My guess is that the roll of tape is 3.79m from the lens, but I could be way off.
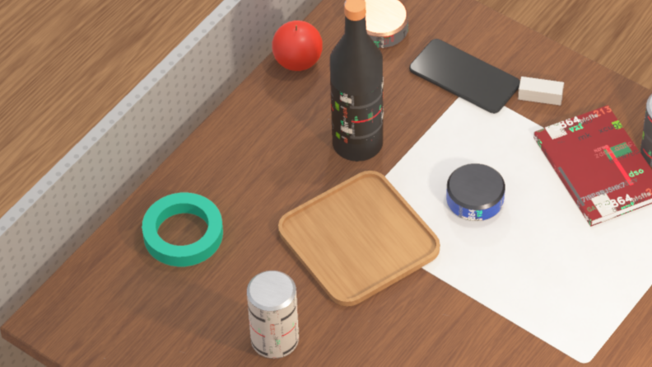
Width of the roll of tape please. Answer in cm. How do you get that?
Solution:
Depth ~ 316.7 cm
Edge pixels: (142, 229), (222, 229)
Size in pixels = 222 - 142 = 80 px
Focal length ~ 2220 px
Physical size = depth * size in pixels / focal length = 316.7 * 80 / 2220 = 11.4 cm
